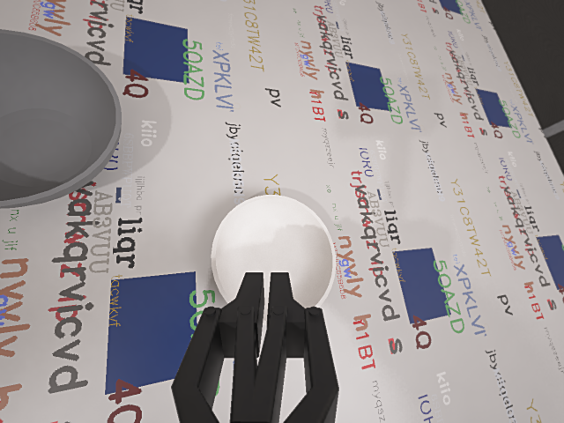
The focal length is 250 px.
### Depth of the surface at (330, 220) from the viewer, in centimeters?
Depth: 24.5 centimeters.

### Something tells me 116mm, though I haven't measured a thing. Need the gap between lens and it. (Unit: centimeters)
The depth is 24.5 centimeters.

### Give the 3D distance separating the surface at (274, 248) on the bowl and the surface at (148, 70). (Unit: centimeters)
The distance is about 19.6 centimeters.

